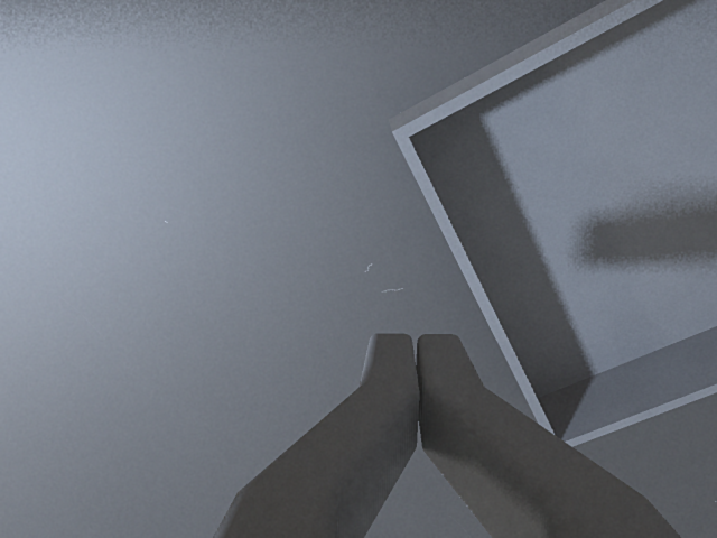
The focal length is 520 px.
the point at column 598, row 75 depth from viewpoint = 6.3 inches.
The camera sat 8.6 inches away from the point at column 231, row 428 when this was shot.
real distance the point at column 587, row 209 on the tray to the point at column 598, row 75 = 1.7 inches.
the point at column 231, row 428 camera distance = 8.6 inches.
